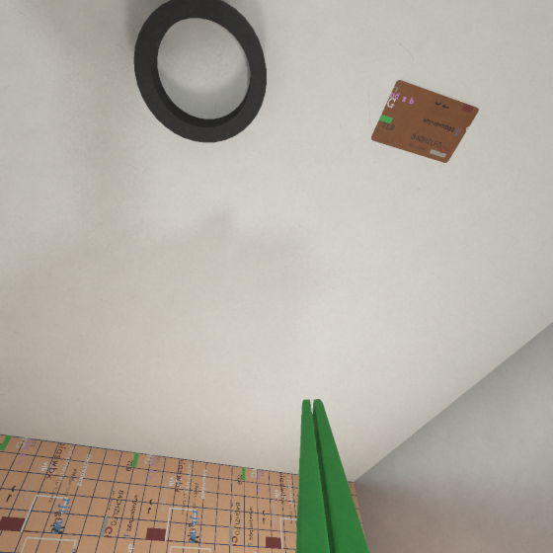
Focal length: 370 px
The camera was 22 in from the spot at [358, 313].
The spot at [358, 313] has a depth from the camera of 22 in.
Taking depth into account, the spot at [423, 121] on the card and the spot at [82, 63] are 13.1 in apart.
